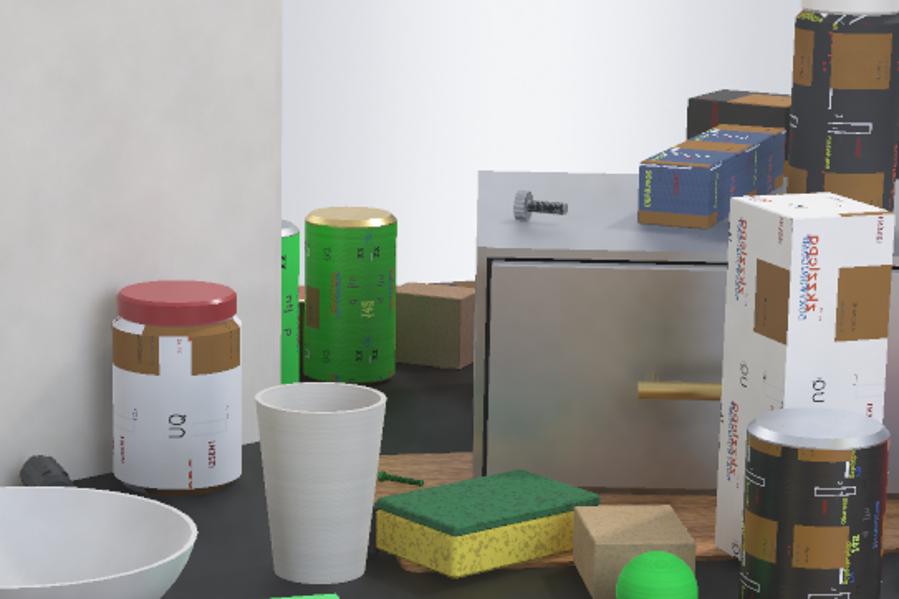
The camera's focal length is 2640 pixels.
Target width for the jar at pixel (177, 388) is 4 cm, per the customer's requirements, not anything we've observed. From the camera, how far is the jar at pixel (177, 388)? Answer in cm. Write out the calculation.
Physical size: about 7.7 cm
Edge pixels: (113, 388), (240, 388)
Apparent size = 240 - 113 = 127 px
Depth = focal length * physical size / apparent size = 2640 * 7.7 / 127 = 160.1 cm
